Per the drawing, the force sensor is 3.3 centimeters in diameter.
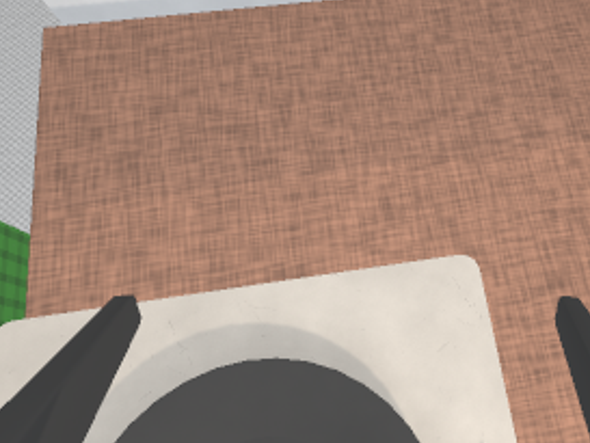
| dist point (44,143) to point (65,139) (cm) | 1.8 |
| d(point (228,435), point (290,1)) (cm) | 44.2 |
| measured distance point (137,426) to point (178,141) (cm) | 23.3 |
